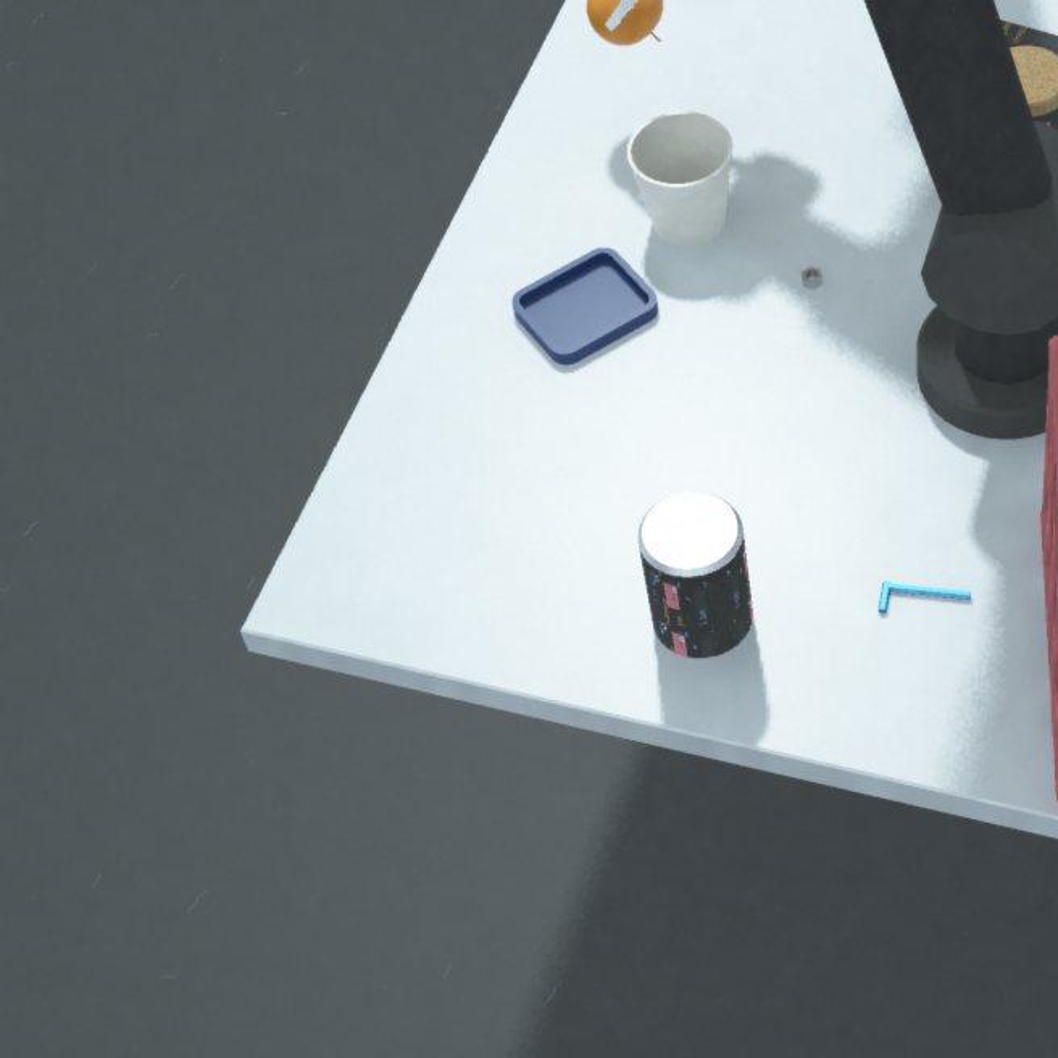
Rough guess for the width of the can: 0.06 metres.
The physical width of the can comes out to 0.07 metres.
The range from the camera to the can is 1.68 metres.
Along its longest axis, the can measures 0.12 metres.
